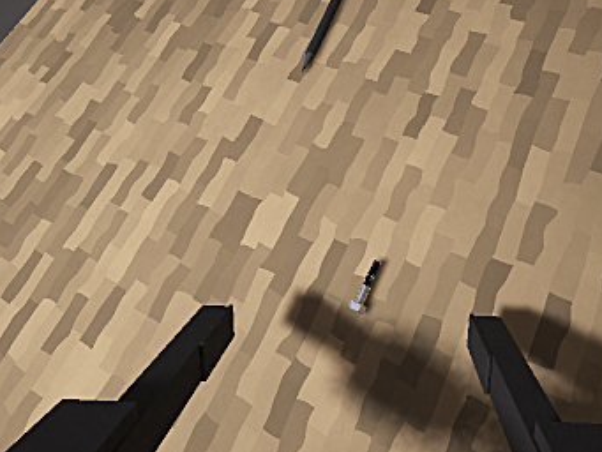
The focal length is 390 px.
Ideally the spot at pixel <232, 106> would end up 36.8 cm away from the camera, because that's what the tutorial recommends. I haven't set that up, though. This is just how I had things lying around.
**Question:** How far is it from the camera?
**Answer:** I'd estimate 27 cm.

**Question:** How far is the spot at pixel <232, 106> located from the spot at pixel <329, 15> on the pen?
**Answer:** About 9.3 cm apart.

